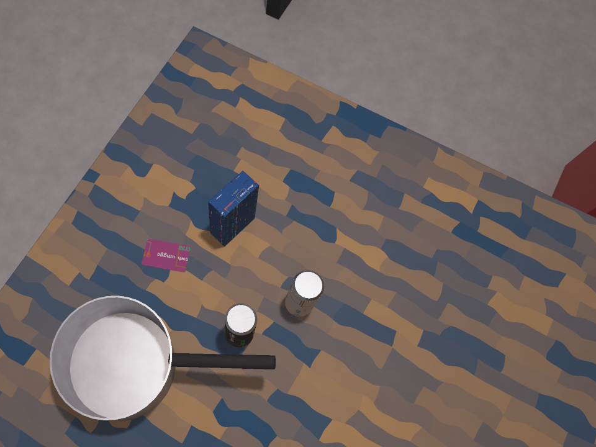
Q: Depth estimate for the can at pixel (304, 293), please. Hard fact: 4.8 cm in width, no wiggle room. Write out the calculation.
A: Real size = 4.8 cm (your figure)
Opposite edges: (291, 287), (317, 300)
Size in the image = √((317 − 291)² + (300 − 287)²) = 29 px
Focal length ≈ 590 px
Distance from the camera = focal length × real size ÷ size in the image = 590 × 4.8 ÷ 29 = 97.7 cm
